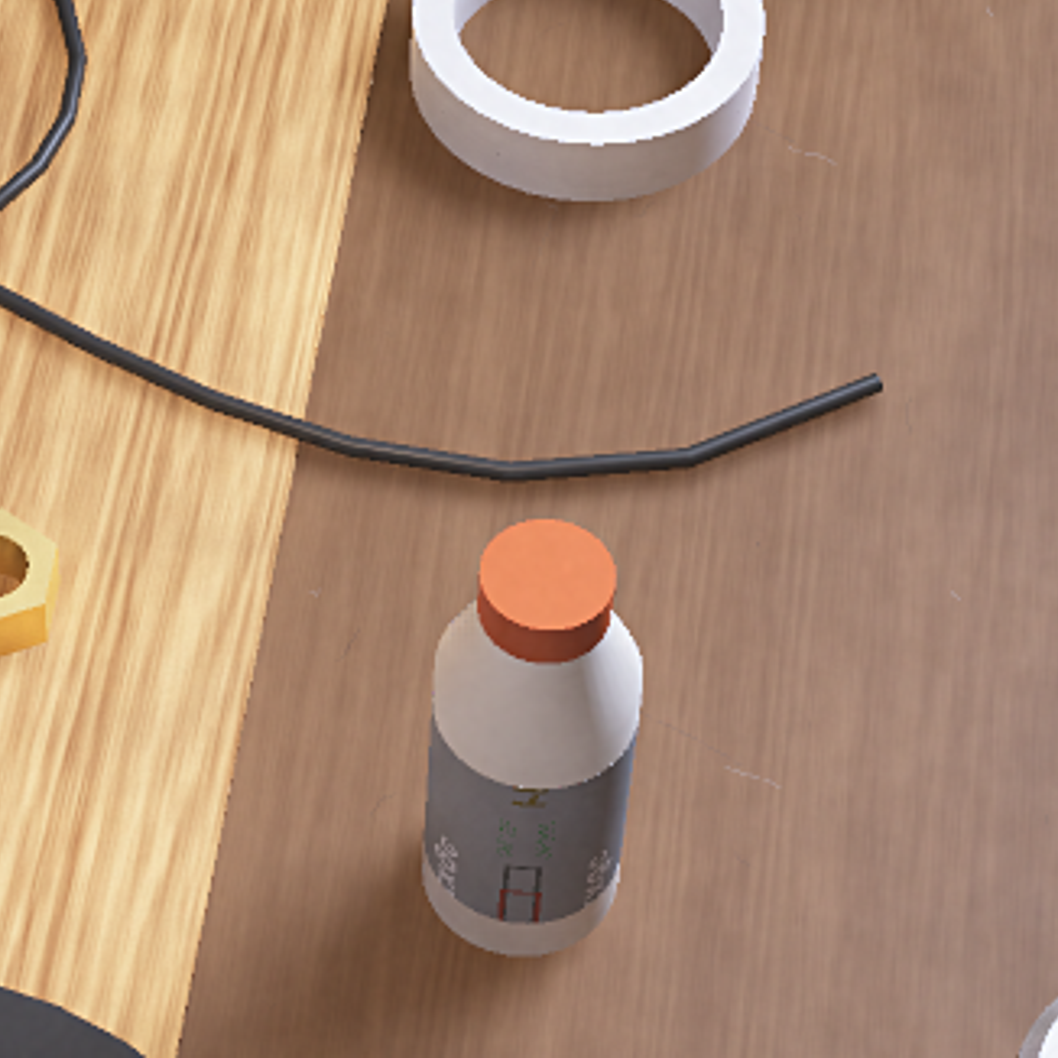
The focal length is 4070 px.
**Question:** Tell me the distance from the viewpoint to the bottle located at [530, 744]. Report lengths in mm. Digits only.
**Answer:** 909

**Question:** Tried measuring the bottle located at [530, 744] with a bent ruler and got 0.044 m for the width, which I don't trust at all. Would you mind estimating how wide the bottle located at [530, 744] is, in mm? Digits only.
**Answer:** 46

